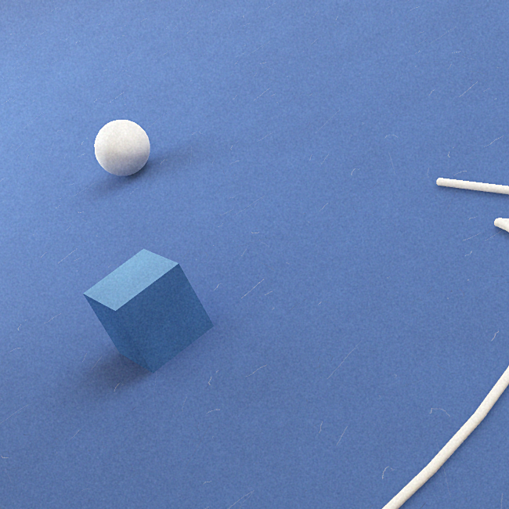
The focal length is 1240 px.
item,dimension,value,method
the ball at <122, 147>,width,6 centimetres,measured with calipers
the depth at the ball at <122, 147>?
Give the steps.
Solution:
Actual size = 6.0 cm (given)
Opposite edges: (102, 128), (142, 167)
Apparent size = √((142 - 102)² + (167 - 128)²) = 56 px
Depth = focal length · actual size / apparent size = 1240 · 6.0 / 56 = 132.9 cm
